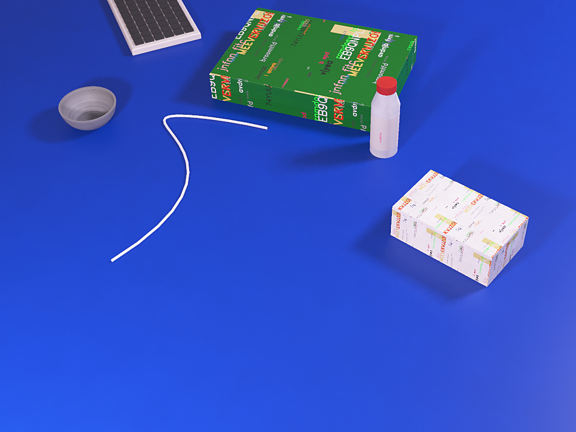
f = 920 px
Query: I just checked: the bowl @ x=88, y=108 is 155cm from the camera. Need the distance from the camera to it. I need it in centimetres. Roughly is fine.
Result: 155cm
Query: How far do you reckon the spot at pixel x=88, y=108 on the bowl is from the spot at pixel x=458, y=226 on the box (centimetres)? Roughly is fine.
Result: 67cm
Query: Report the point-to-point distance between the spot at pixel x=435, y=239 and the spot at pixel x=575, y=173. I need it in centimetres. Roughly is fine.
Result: 29cm
